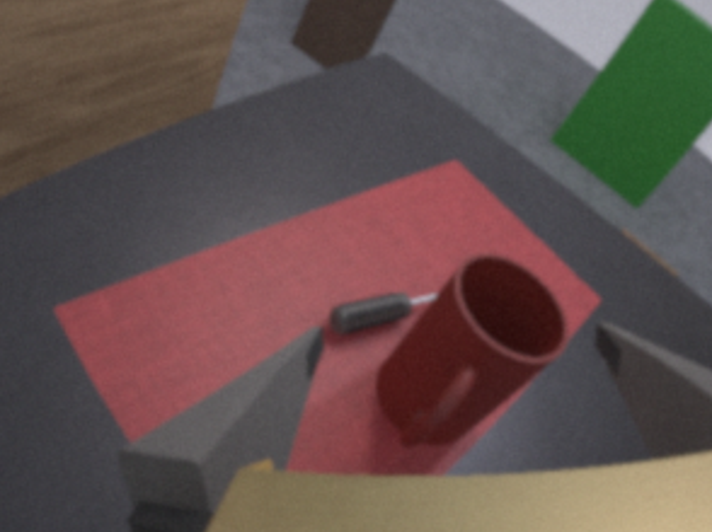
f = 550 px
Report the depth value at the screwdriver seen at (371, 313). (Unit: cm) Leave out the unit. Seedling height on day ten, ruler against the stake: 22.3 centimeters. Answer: 37.6
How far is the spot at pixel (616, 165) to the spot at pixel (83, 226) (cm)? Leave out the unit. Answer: 270.9
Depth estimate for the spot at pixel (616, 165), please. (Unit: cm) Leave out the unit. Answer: 255.4
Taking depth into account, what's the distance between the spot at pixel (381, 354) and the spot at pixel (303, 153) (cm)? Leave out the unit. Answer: 20.7
